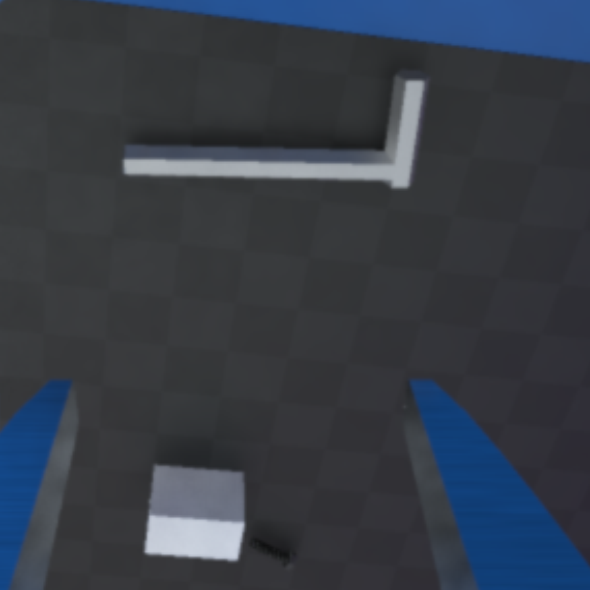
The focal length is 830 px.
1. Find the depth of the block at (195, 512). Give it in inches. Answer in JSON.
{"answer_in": 12}
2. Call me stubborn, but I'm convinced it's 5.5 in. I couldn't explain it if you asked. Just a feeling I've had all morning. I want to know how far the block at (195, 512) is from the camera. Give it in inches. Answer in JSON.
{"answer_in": 12}
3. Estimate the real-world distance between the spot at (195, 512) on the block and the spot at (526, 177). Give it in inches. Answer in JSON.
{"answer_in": 6.4}
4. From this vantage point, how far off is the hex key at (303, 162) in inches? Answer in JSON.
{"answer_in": 9.3}
